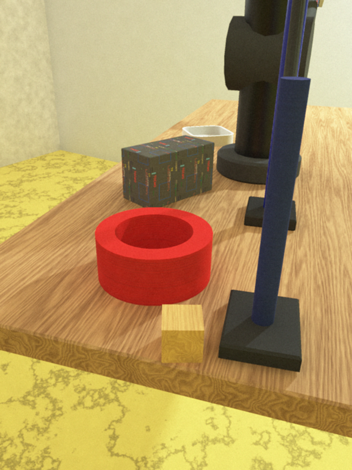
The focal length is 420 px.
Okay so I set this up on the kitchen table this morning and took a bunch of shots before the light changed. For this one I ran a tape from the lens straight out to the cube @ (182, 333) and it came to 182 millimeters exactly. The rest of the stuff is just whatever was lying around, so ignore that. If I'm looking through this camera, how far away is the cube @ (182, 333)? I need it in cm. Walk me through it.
Depth = 18.2 cm (your figure)
No estimate is needed, so the answer is 18.2 cm.
